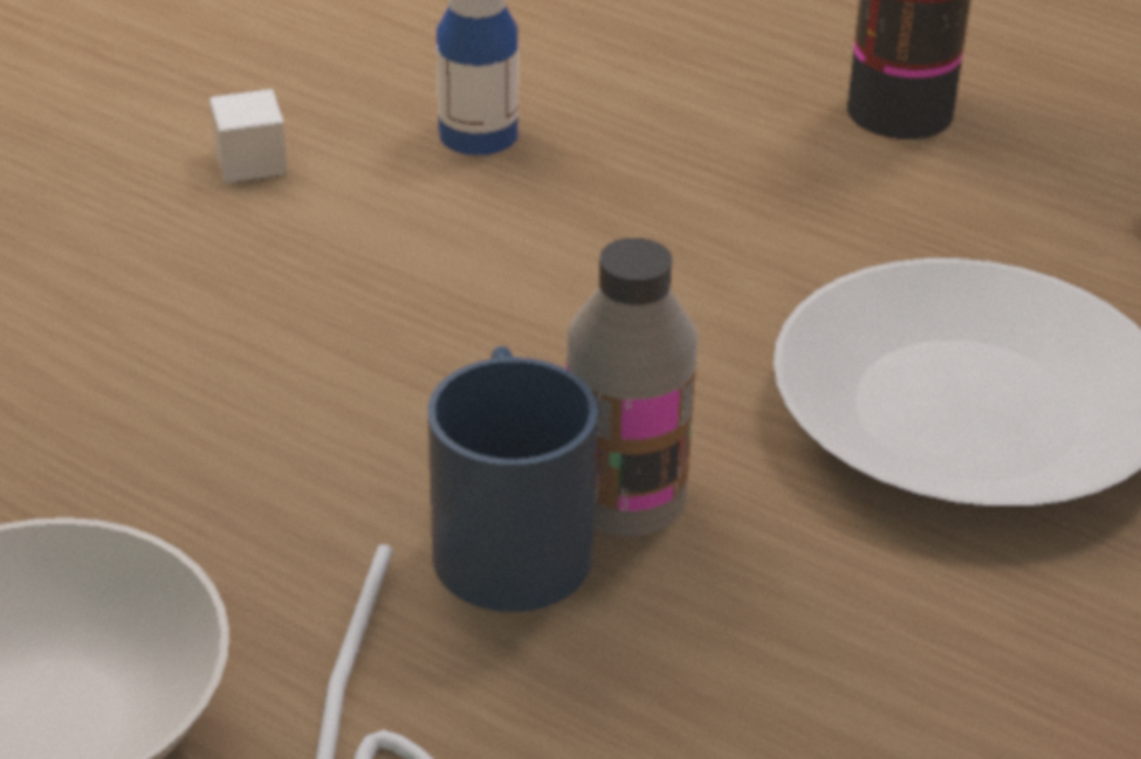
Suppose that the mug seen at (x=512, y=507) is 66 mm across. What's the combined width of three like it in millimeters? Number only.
198
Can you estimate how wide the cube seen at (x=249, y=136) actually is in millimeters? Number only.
35
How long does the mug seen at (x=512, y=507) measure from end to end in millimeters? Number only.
107
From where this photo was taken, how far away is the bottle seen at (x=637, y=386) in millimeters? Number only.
878
